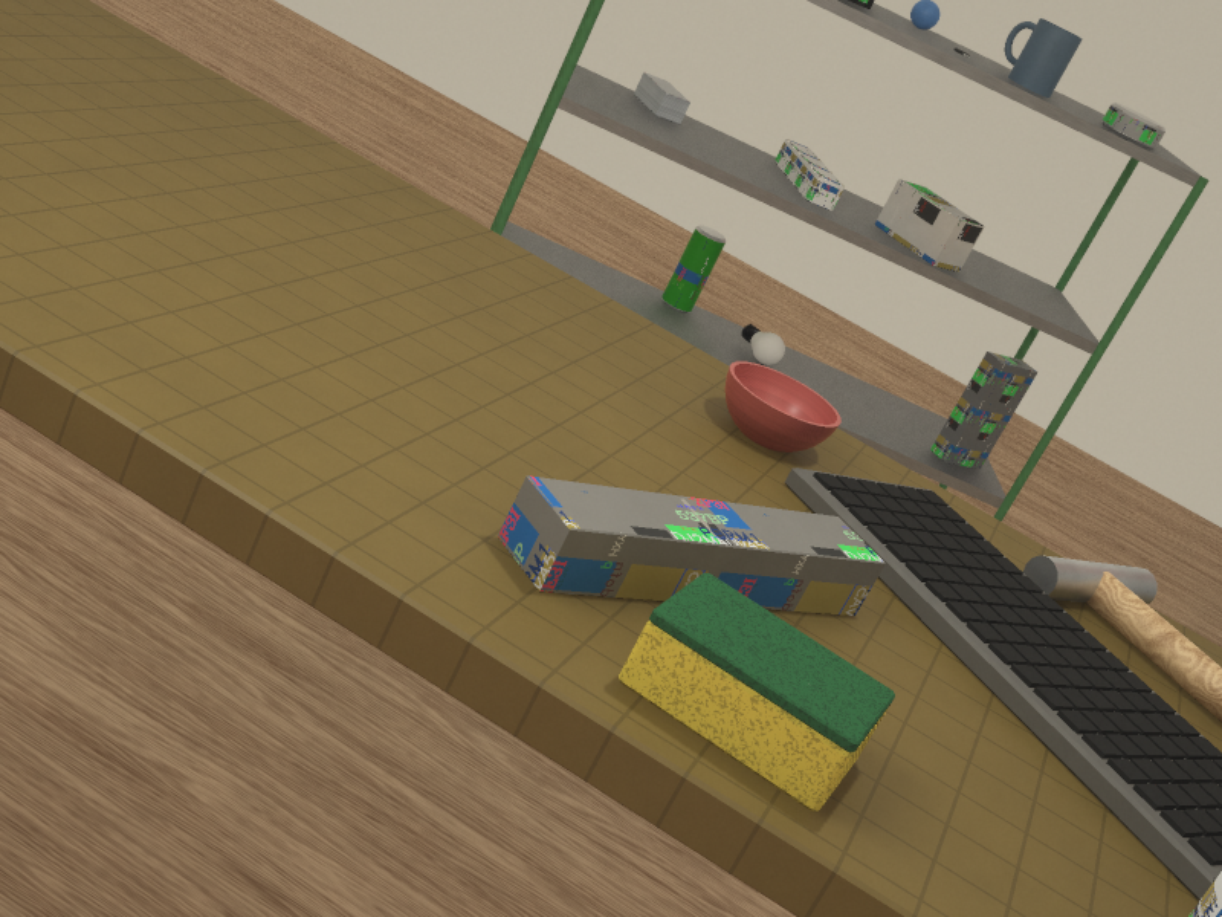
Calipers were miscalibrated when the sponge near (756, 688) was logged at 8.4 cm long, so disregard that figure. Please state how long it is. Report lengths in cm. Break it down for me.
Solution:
Distance ≈ 69.2 cm
Opposite edges: (649, 616), (859, 755)
Span in the image = √((859 - 649)² + (755 - 616)²) = 252 px
Focal length ≈ 1650 px
Real span = distance × span in the image / focal length = 69.2 × 252 / 1650 = 10.6 cm
